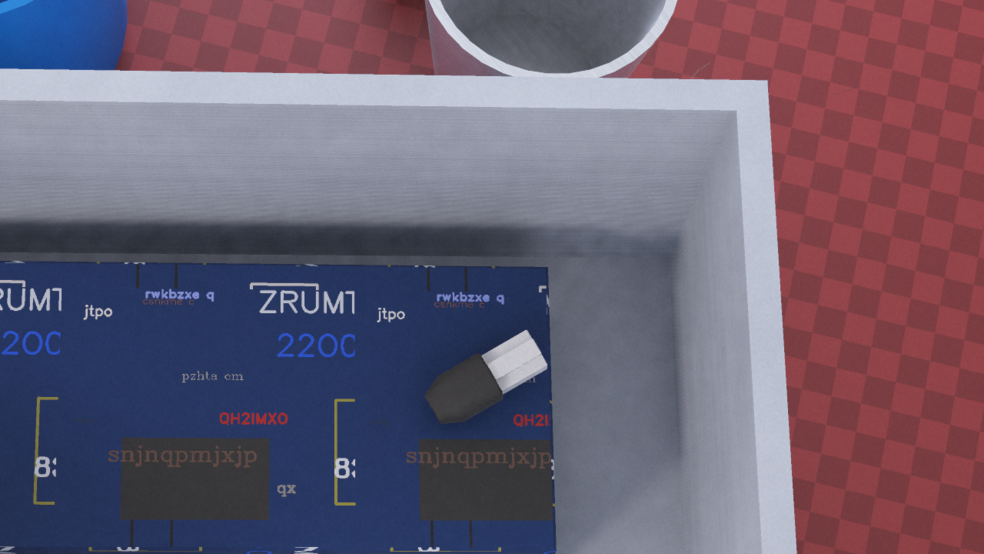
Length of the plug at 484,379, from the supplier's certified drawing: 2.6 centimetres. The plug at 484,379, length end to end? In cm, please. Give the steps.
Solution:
Actual size ≈ 2.6 cm (as stated)
No estimate is needed, so the answer is 2.6 cm.
